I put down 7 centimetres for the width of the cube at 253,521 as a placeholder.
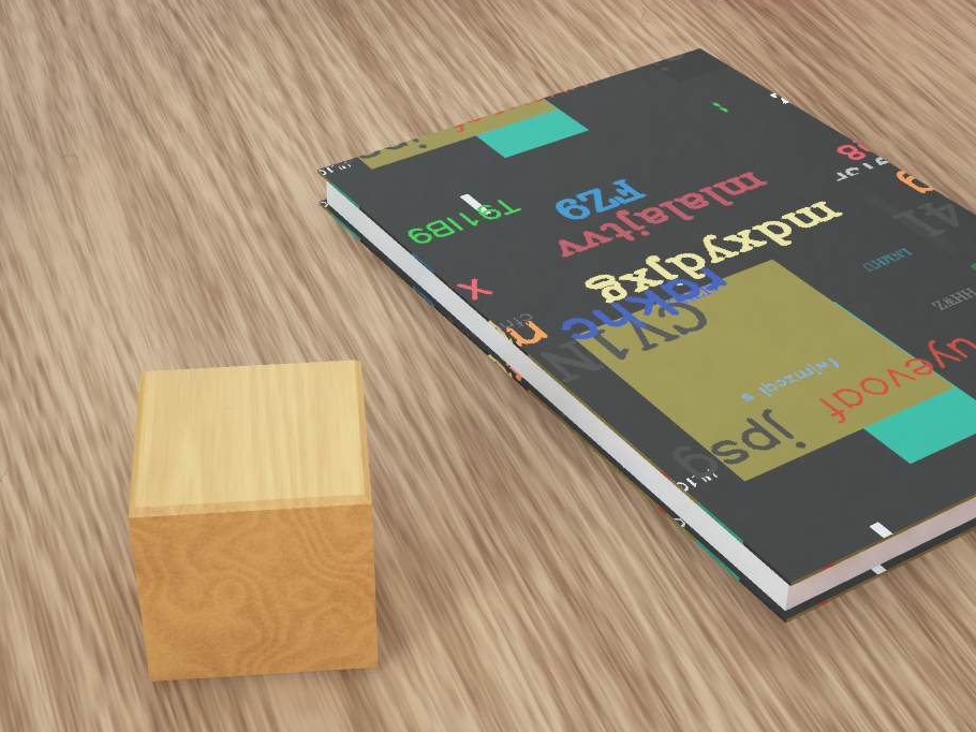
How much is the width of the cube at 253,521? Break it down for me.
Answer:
Depth ≈ 34.7 cm
Opposite edges: (129, 527), (371, 512)
Span in pixels = √((371 - 129)² + (527 - 512)²) = 242 px
Focal length ≈ 1890 px
True span = depth × span in pixels / focal length = 34.7 × 242 / 1890 = 4.4 cm
